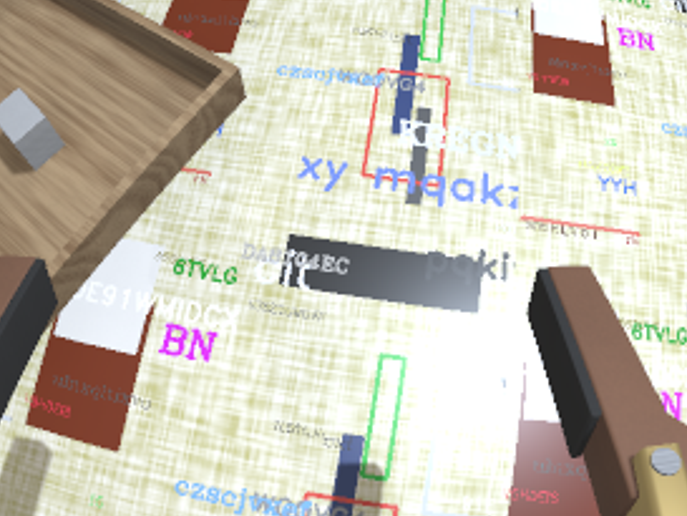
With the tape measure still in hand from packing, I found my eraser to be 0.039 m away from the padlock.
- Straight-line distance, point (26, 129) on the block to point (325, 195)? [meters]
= 0.133
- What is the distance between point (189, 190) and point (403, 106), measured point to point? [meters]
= 0.102
